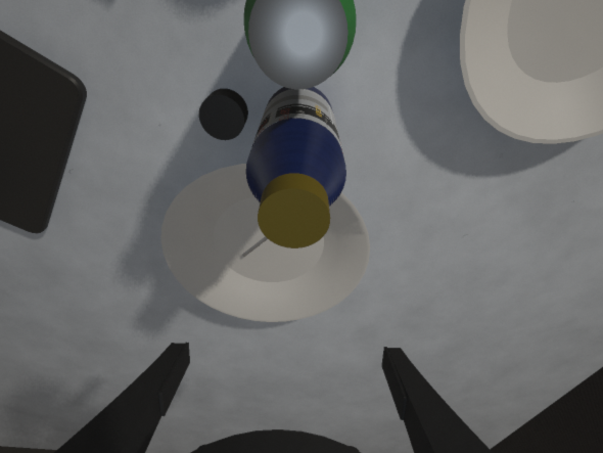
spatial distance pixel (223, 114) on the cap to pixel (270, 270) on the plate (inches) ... 6.3
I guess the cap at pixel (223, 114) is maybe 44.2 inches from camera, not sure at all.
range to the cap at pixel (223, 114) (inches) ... 8.4
